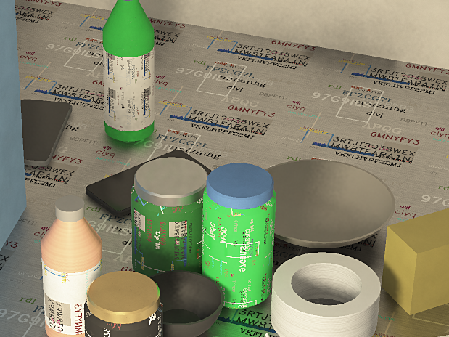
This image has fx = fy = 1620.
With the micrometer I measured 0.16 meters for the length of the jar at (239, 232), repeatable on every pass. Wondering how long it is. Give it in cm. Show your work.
Real span = 16.0 cm, as given
There's nothing to calculate: the length is 16.0 cm.
